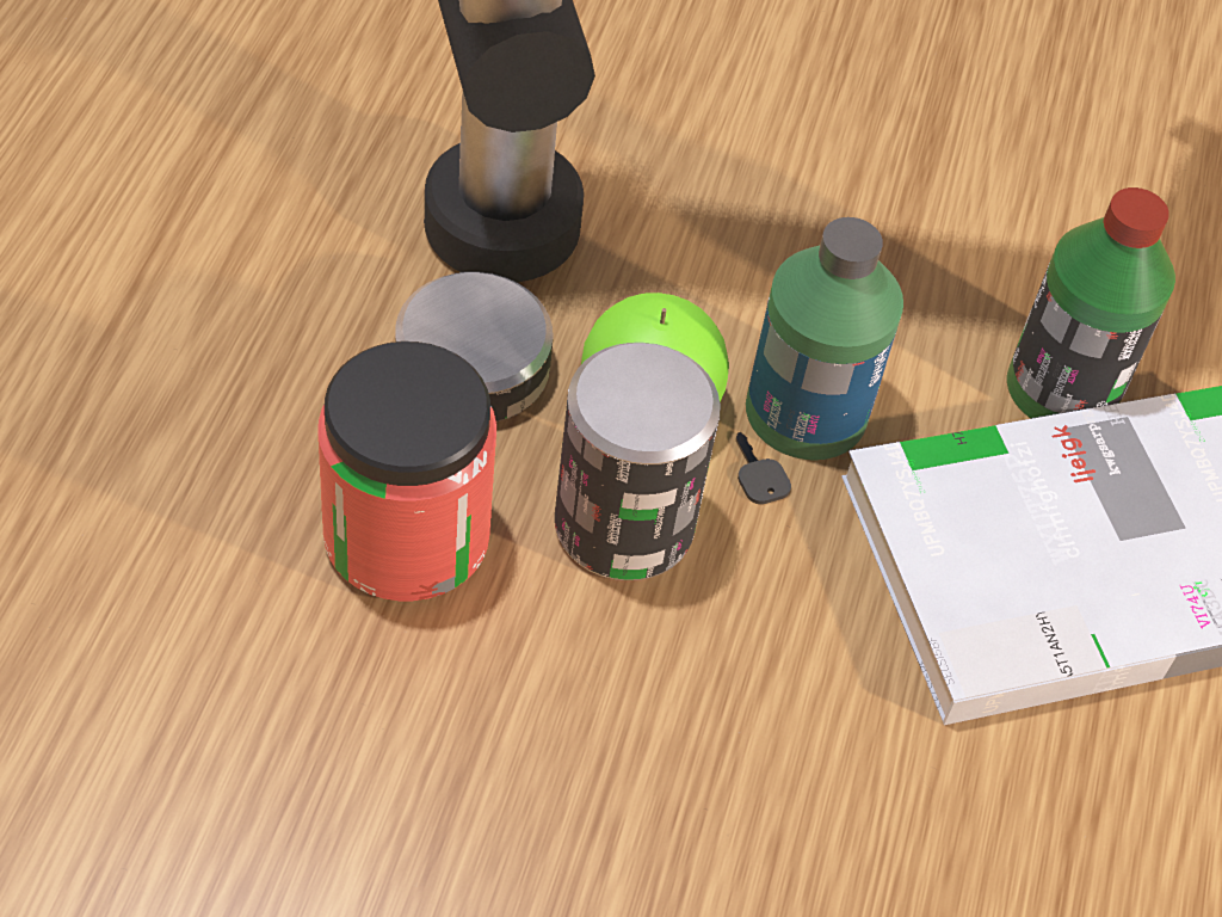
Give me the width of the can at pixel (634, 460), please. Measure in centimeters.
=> 7.2 cm
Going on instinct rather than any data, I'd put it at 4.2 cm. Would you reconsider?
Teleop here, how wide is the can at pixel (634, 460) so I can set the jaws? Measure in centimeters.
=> 7.2 cm
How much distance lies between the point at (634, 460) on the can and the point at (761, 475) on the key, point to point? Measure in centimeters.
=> 14.8 cm
